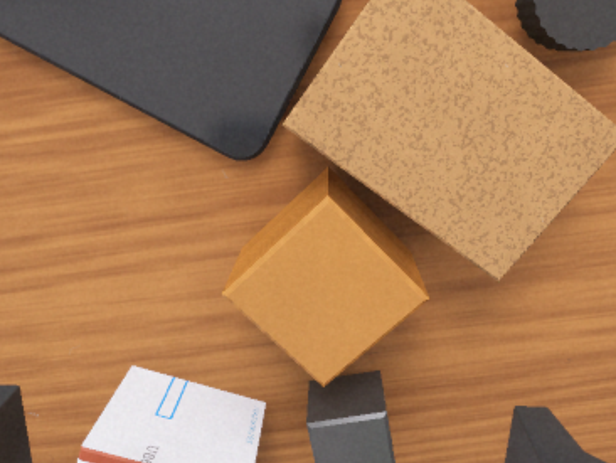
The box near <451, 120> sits 14.9 cm from the camera.
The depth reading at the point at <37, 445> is 24.3 cm.
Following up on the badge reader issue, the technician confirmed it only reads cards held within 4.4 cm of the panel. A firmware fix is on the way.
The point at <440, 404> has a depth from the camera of 23 cm.
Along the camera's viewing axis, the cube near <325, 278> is 16.4 cm out.
